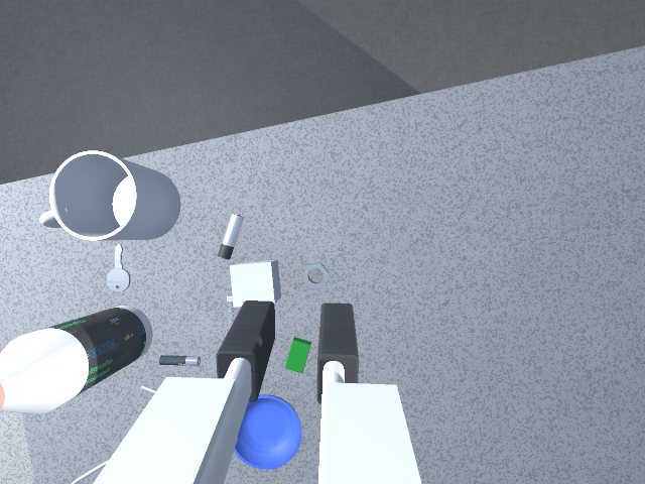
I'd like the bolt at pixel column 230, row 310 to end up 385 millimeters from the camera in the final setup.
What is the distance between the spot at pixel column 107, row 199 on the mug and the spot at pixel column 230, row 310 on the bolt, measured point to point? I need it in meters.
~0.184 m
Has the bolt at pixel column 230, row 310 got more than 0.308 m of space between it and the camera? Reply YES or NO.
YES
